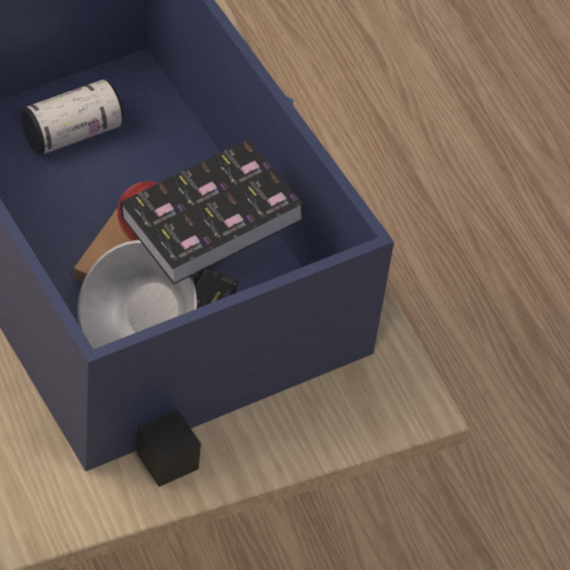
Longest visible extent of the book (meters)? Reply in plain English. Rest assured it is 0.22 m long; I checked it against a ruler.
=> 0.22 metres.
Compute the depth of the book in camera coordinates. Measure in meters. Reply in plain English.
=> 3.3 metres.
